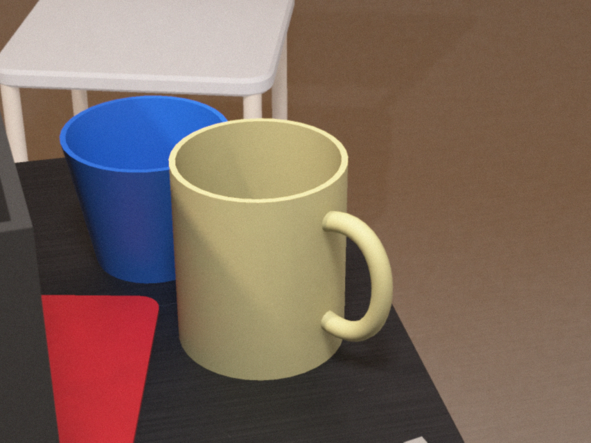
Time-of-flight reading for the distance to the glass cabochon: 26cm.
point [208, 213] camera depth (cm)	58
